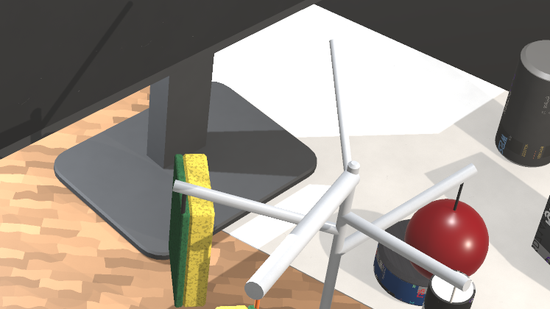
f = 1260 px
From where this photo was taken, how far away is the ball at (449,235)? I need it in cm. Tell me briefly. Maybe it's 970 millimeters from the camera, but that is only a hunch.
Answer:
95.5 centimeters from the camera.
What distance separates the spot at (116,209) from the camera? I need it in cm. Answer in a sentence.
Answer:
It's roughly 117.4 centimeters from the lens.
